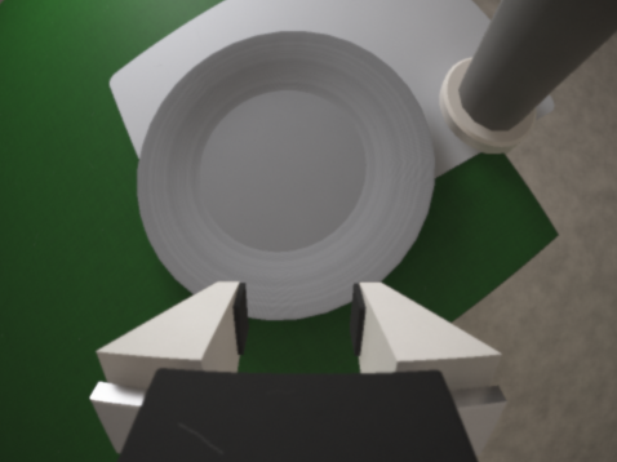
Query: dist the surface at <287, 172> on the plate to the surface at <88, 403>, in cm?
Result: approx. 32 cm
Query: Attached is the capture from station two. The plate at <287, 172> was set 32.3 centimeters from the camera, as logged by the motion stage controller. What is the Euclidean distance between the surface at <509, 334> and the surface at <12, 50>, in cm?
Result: approx. 133.2 cm
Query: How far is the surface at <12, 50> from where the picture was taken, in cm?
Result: approx. 41.7 cm
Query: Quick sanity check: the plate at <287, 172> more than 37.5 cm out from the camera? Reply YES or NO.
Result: NO
